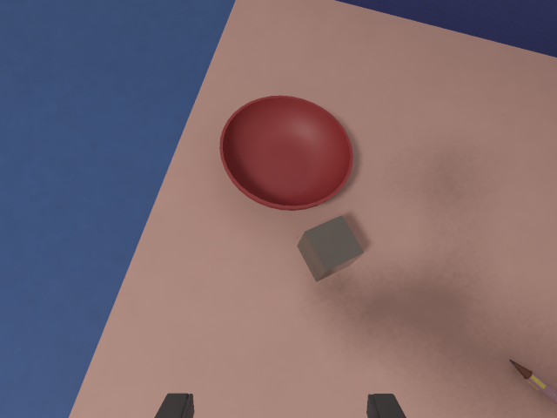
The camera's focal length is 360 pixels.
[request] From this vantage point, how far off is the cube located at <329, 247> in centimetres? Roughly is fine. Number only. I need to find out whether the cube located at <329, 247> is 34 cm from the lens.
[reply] 32
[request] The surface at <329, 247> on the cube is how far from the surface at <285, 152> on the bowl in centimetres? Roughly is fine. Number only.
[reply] 13
